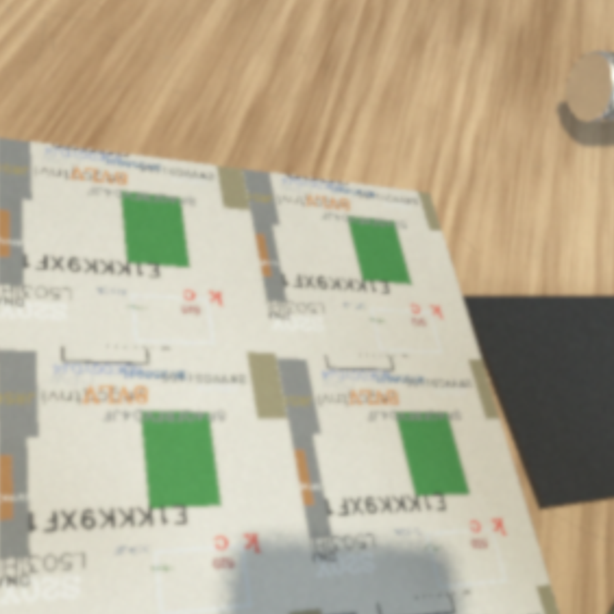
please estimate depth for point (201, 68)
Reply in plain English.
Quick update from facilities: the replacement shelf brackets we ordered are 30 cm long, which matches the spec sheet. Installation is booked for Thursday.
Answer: Around 28 cm.
